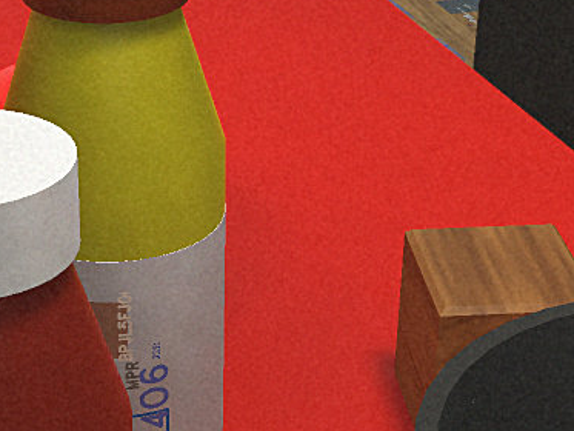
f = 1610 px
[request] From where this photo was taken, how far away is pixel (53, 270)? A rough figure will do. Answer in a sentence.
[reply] The camera is 20 centimeters from pixel (53, 270).
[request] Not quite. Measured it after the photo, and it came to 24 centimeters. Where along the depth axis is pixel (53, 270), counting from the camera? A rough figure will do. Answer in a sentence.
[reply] The depth is 24 centimeters.
